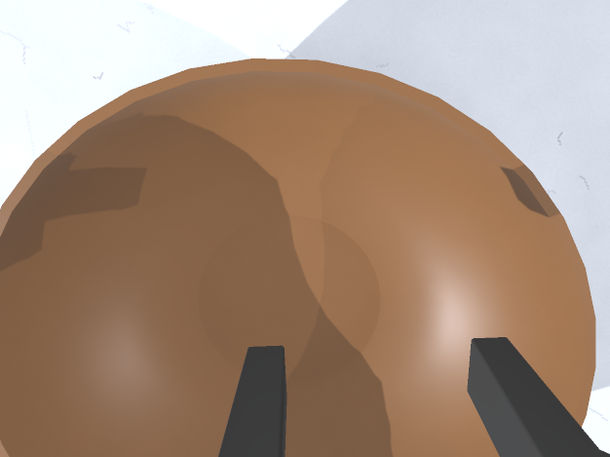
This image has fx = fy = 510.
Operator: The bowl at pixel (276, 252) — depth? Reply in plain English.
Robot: Along the camera's viewing axis, the bowl at pixel (276, 252) is 0.201 meters out.
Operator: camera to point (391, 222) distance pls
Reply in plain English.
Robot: Point (391, 222) is at a depth of 0.194 meters.
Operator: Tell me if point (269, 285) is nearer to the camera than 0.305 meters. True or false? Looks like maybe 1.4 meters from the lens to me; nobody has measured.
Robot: true
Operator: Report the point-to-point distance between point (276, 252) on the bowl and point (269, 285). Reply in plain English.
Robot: Straight-line distance, point (276, 252) on the bowl to point (269, 285): 0.014 meters.
